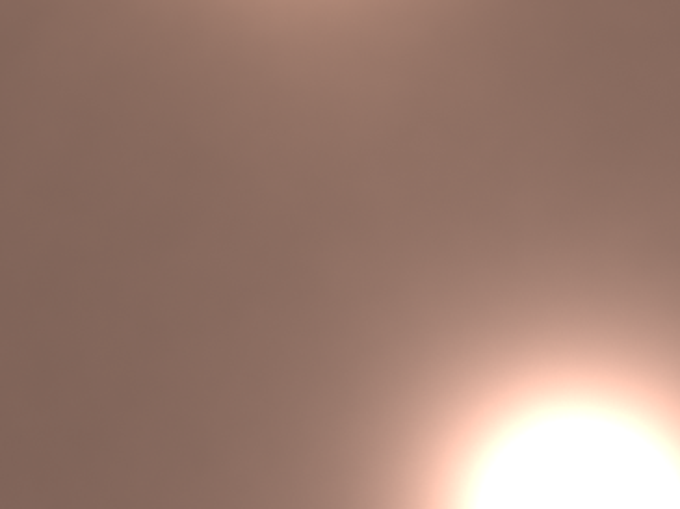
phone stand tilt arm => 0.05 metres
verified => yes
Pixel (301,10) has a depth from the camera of 0.32 metres.
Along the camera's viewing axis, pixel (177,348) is 0.29 metres out.
